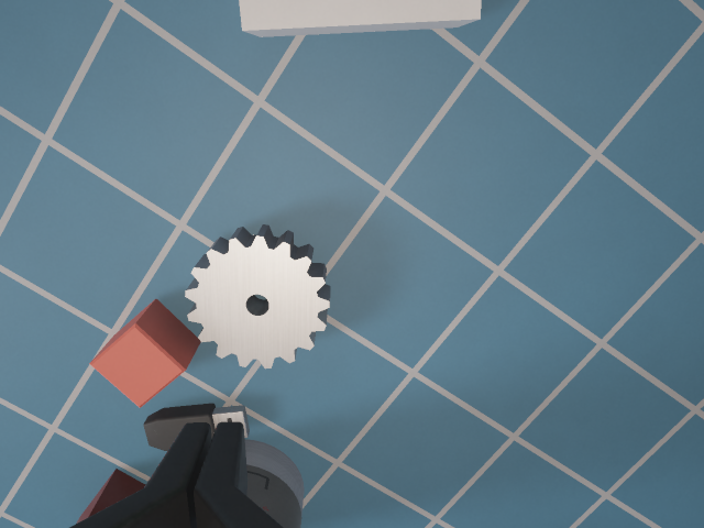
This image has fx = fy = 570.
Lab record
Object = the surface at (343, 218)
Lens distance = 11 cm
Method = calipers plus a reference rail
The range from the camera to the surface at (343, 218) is 11 cm.
